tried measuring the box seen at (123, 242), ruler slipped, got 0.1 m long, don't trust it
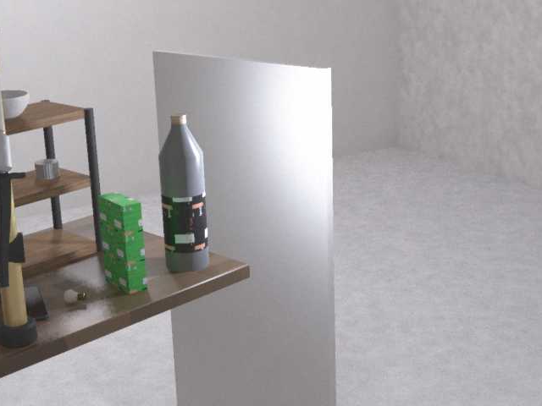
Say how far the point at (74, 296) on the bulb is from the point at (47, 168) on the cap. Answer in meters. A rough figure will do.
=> 0.4 m
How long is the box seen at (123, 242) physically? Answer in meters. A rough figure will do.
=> 0.2 m
